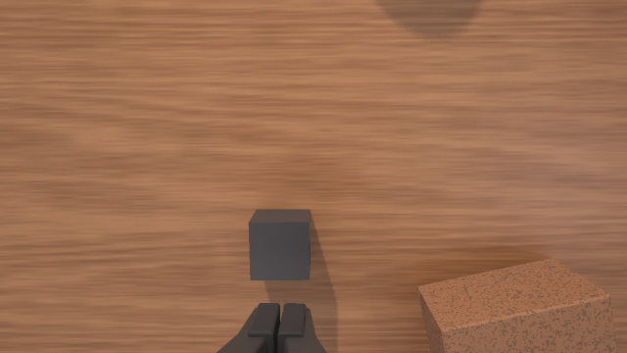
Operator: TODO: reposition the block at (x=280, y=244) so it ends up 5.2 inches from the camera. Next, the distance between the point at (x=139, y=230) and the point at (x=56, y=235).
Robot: 1.4 inches.
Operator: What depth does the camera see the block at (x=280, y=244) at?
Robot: 7 inches.
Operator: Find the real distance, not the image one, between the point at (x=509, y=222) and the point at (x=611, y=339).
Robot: 2.2 inches.
